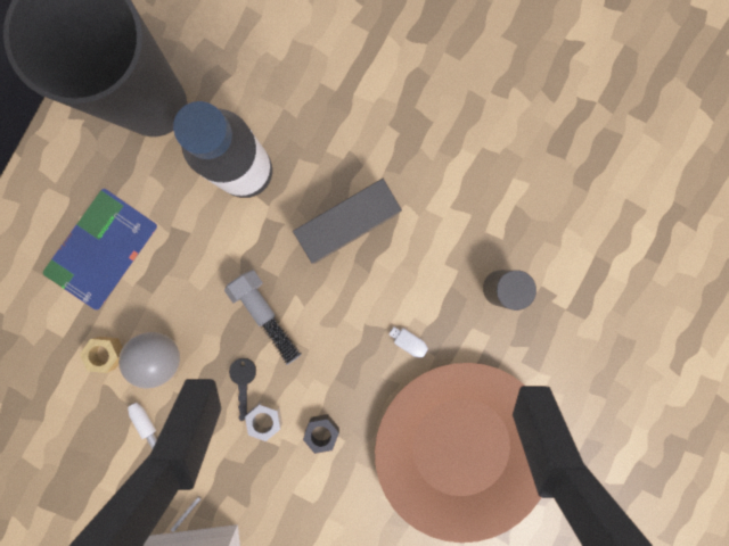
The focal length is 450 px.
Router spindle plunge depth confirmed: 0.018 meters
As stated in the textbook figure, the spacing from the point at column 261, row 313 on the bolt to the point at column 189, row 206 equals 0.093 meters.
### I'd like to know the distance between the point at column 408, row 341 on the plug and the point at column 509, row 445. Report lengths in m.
0.106 meters

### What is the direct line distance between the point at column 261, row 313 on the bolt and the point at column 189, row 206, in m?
0.093 meters

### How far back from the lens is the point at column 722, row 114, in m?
0.332 meters.

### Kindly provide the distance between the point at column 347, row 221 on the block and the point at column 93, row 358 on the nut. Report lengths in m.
It comes to 0.2 meters.

